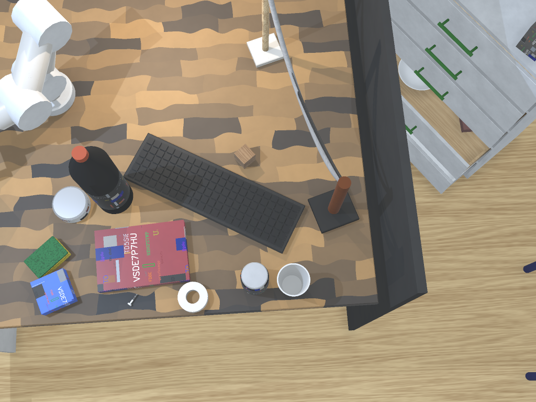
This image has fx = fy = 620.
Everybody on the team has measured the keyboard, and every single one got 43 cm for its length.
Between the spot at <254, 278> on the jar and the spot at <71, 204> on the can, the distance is 48 cm.
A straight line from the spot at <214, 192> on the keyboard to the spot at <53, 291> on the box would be 43 cm long.
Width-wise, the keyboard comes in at 13 cm.
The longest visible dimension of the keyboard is 43 cm.
